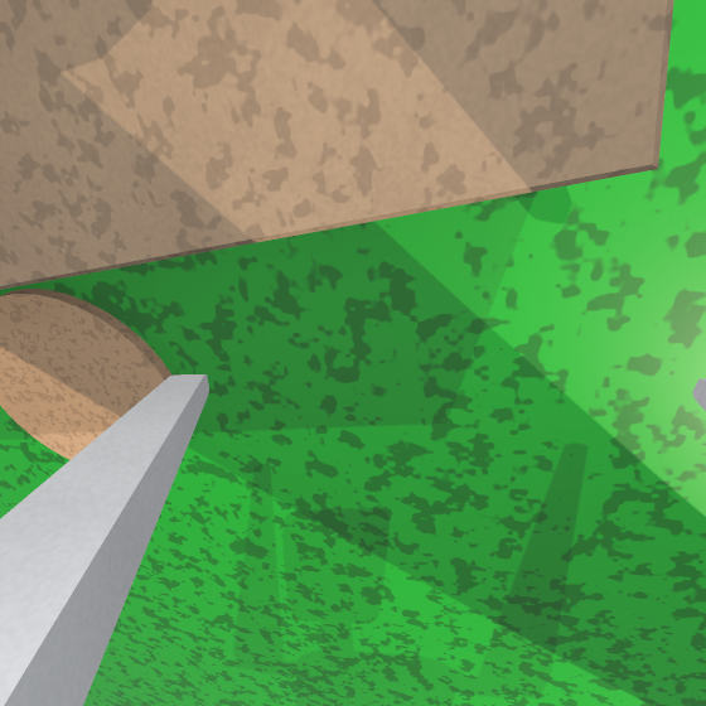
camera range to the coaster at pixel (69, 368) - 162 mm.
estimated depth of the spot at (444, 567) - 185 mm.
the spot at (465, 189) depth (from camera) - 52 mm.
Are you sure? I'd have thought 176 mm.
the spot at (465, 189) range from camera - 52 mm.
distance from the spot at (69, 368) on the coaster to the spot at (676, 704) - 294 mm.
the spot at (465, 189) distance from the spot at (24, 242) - 66 mm.
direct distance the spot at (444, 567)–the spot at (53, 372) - 170 mm.
